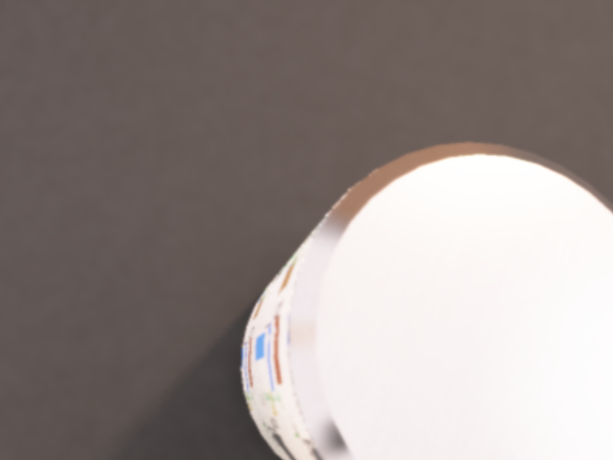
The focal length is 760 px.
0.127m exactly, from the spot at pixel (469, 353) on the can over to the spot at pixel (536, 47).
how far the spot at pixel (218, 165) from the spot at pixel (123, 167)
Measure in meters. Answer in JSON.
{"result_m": 0.021}
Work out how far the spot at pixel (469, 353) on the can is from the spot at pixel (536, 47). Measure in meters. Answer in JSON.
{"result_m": 0.127}
